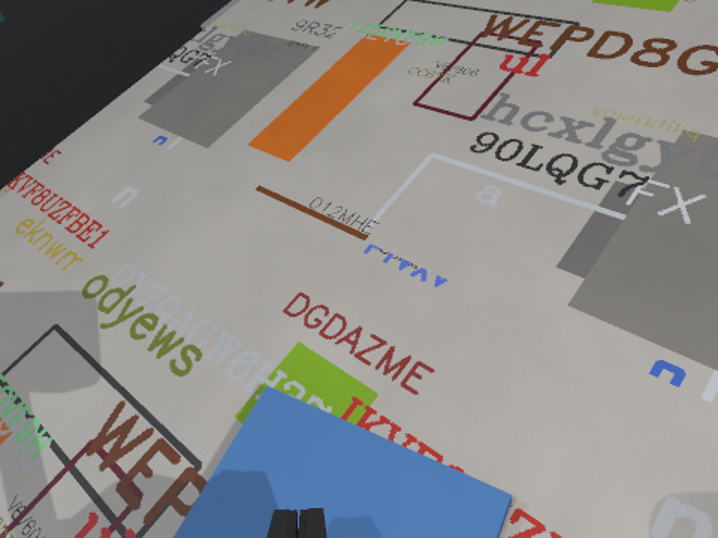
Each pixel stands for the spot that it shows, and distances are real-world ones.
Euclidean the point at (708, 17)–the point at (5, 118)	245.3 centimetres
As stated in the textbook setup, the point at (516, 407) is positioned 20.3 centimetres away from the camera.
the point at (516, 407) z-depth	20.3 centimetres
